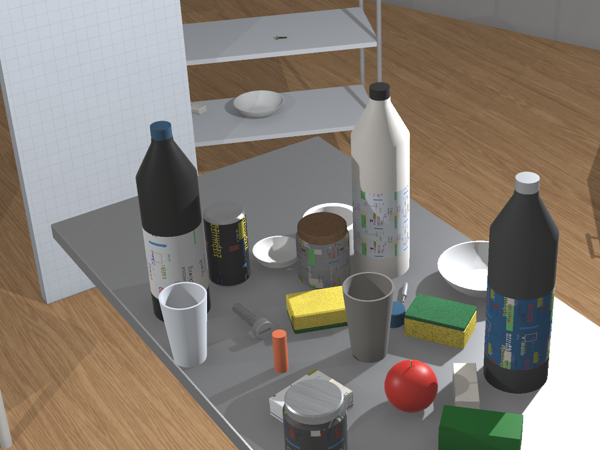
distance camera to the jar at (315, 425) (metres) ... 1.4
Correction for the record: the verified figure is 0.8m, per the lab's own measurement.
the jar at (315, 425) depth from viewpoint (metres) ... 0.8
